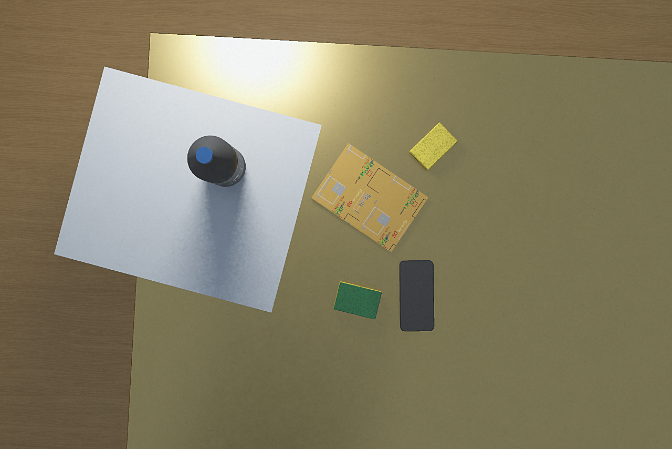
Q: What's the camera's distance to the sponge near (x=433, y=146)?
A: About 1.86 m
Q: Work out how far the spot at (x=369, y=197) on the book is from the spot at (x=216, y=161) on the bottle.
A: About 0.4 m
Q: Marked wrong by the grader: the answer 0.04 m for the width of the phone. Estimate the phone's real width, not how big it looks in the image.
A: About 0.07 m
